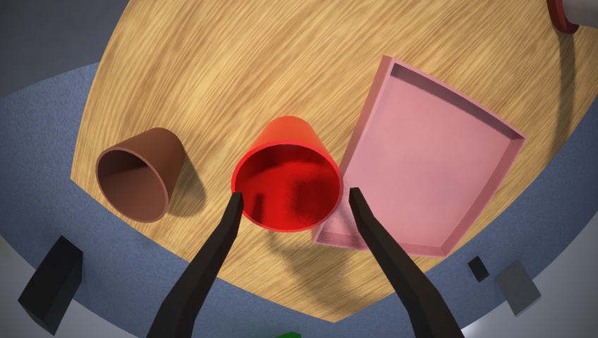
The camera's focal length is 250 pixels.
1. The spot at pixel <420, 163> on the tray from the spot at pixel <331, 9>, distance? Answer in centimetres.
20.1
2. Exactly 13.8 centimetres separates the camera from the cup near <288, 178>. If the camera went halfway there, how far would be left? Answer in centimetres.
6.9
